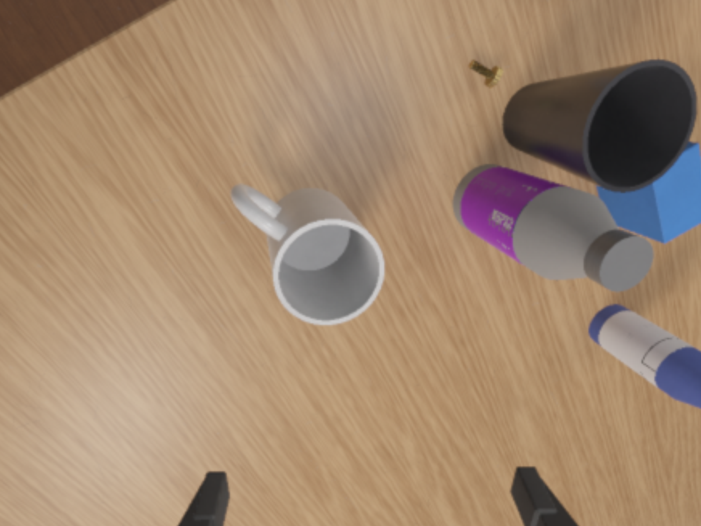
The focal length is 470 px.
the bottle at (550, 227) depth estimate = 0.27 m.
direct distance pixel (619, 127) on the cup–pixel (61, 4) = 0.857 m.
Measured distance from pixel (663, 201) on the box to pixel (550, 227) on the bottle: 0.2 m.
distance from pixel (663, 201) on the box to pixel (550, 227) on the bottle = 0.2 m.
